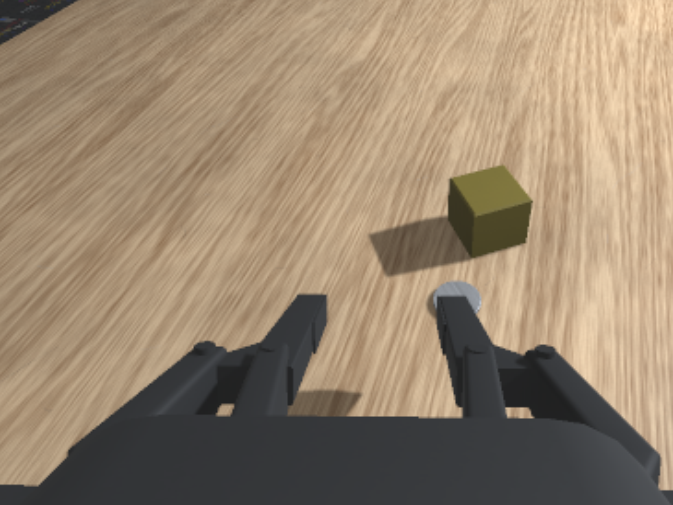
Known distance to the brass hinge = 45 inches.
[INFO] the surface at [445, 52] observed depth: 14 inches.
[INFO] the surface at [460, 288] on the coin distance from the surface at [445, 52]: 8 inches.
